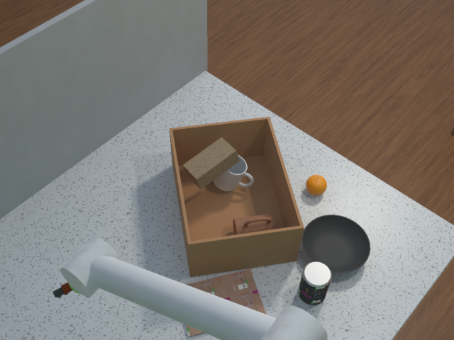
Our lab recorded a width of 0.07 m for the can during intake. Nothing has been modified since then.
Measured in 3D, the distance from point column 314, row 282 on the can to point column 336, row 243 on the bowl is 0.23 m.
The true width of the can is 0.07 m.
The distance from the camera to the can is 1.46 m.
